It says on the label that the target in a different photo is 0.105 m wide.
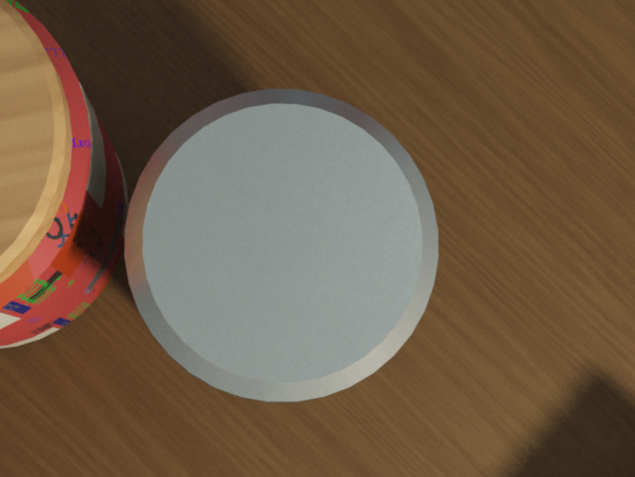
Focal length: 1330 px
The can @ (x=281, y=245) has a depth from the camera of 0.275 m.
